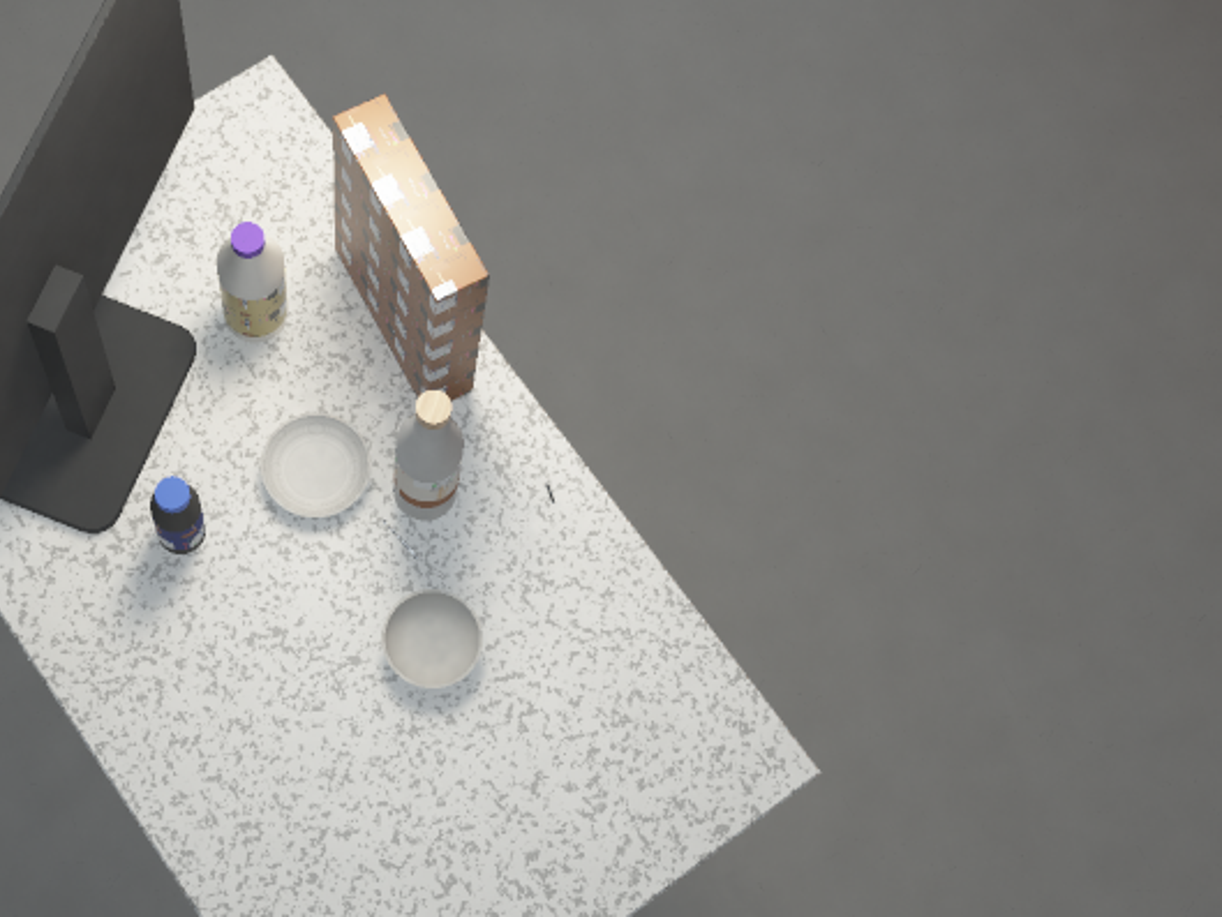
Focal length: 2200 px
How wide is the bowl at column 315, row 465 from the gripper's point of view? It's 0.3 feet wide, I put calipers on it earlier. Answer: 0.3 feet
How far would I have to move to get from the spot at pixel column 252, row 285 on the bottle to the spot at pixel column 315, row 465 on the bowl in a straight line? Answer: about 0.6 feet
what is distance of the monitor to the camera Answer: about 5.3 feet
